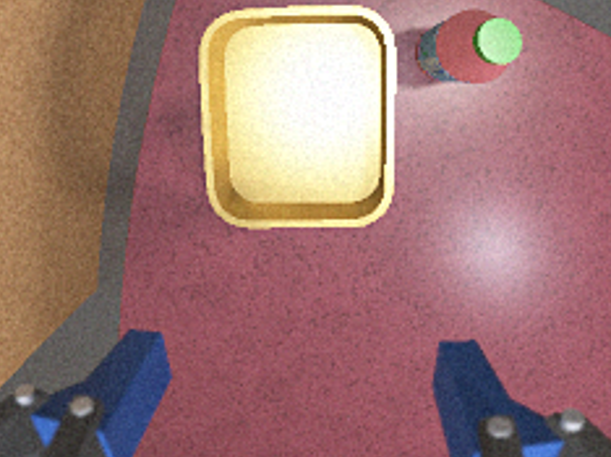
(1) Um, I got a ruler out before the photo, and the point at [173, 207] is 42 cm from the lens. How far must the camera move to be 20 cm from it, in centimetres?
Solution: Going by the figure you gave, it's 22 cm.
